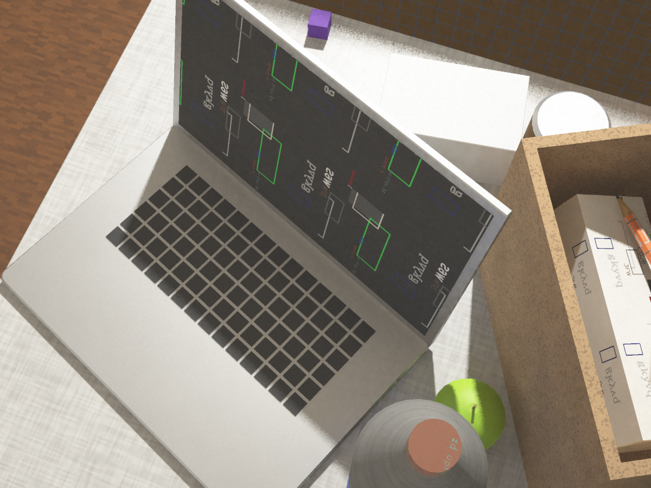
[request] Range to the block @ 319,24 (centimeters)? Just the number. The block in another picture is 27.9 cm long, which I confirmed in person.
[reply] 94.6
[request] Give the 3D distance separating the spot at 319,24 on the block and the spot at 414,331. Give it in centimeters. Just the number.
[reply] 36.3
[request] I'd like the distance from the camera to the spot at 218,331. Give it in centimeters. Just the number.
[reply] 81.7
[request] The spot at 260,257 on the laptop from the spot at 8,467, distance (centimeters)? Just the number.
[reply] 30.2
